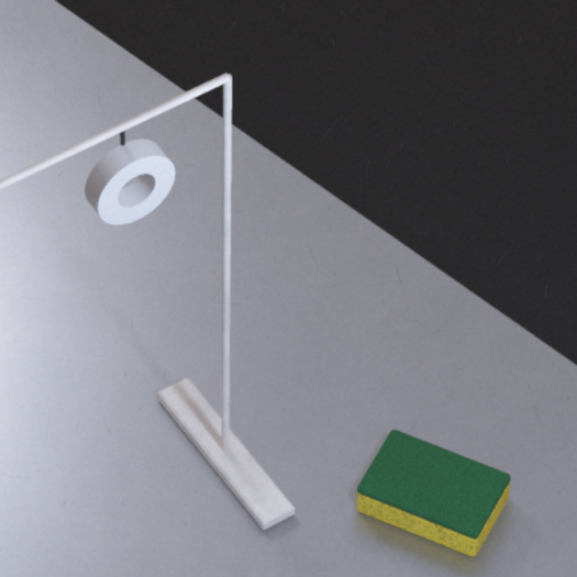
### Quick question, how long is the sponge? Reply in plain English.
It's about 0.11 meters long.

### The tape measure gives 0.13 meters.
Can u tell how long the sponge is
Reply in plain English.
No need to estimate: it's 0.13 meters.

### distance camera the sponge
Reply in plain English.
Depth: 3.8 meters.

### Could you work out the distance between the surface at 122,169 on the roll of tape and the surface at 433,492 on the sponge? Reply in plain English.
I get 0.55 meters.

